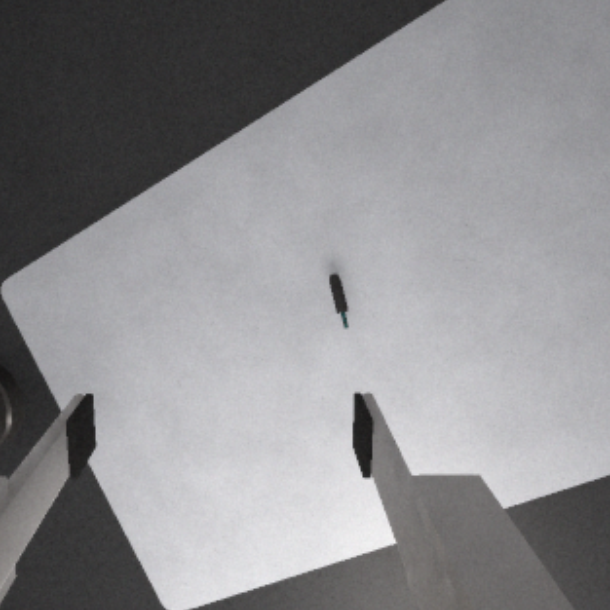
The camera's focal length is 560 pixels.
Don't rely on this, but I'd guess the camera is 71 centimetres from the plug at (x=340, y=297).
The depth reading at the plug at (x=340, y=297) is 45 centimetres.
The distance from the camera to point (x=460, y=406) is 45 centimetres.
